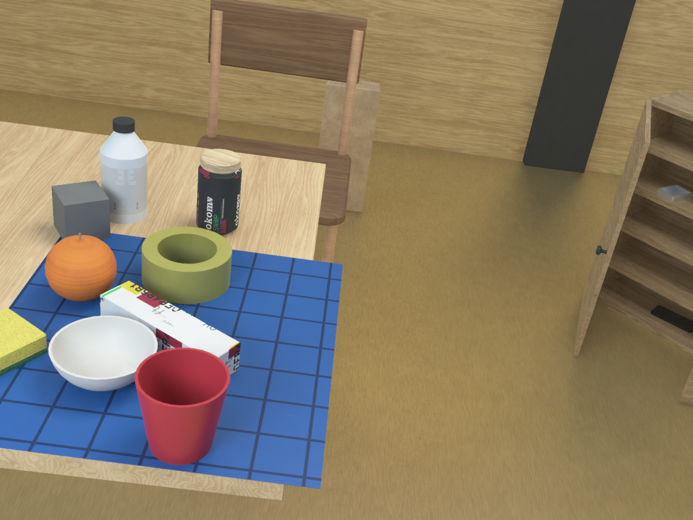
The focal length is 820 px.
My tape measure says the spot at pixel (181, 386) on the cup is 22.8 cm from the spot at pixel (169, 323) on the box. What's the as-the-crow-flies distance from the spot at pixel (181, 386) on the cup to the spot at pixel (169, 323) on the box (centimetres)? 22.8 cm
